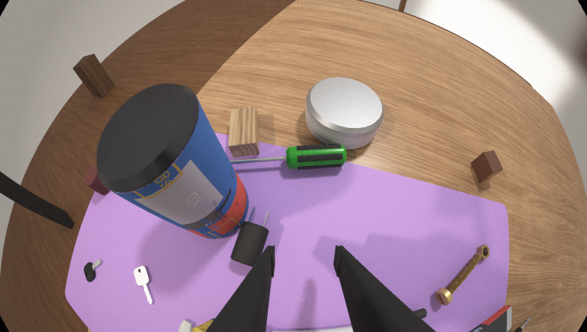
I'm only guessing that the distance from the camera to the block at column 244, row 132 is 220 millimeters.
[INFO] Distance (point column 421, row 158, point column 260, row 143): 185 millimeters
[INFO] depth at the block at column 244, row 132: 197 millimeters
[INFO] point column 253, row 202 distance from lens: 186 millimeters
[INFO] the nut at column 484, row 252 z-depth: 144 millimeters
